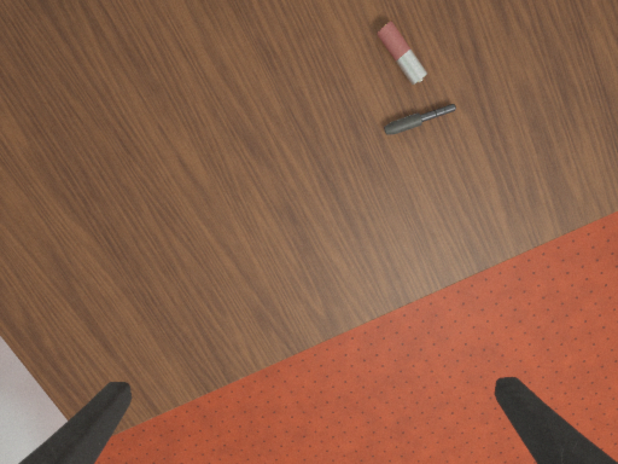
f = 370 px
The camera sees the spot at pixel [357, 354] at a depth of 106.3 centimetres.
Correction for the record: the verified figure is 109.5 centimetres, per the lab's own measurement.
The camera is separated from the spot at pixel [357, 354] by 109.5 centimetres.
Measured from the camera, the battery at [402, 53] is 30 centimetres away.
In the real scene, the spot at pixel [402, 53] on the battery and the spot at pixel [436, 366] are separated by 101.5 centimetres, point to point.
